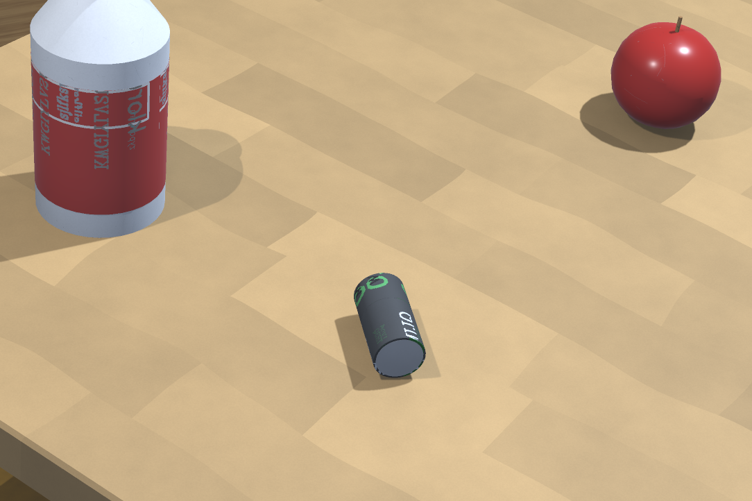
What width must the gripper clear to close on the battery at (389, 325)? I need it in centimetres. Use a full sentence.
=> Measured across, the battery at (389, 325) comes to 2.5 cm.
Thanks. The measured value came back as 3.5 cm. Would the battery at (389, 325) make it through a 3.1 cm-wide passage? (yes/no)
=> No.
